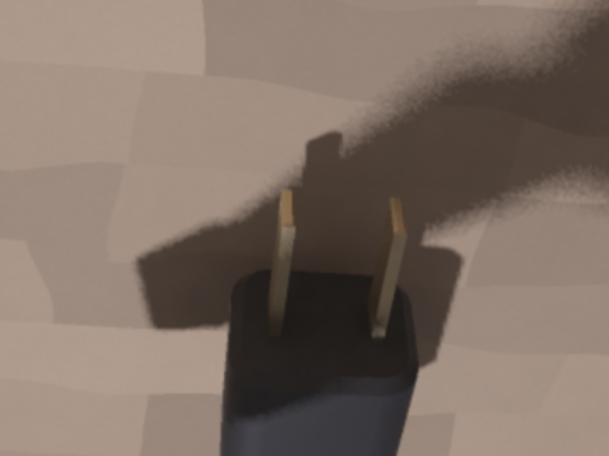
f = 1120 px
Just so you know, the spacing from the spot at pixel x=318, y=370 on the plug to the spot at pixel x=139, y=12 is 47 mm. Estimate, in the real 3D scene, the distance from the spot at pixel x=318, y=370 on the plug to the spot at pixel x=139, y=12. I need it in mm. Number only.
47
